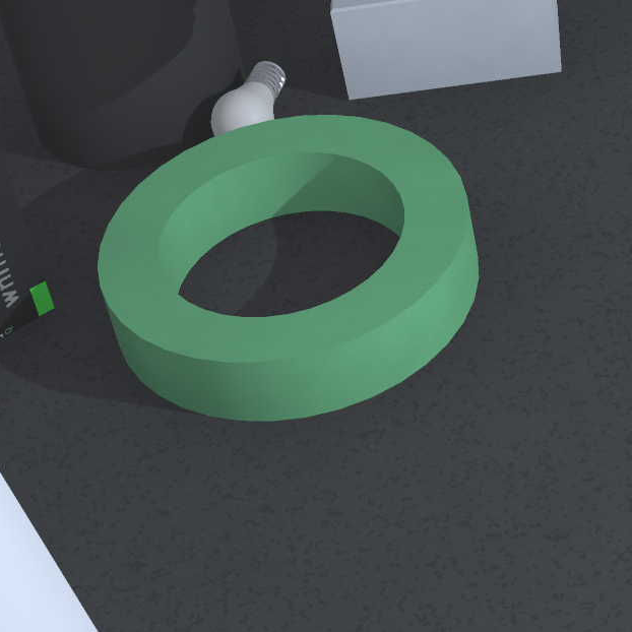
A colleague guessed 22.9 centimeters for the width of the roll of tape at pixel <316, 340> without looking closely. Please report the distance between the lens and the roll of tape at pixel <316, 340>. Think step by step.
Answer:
True span ≈ 11.0 cm
Edge pixels: (109, 313), (470, 223)
Span in the image = √((470 − 109)² + (313 − 223)²) = 372 px
Focal length ≈ 2340 px
Distance = focal length × true span / span in the image = 2340 × 11.0 / 372 = 69.2 cm
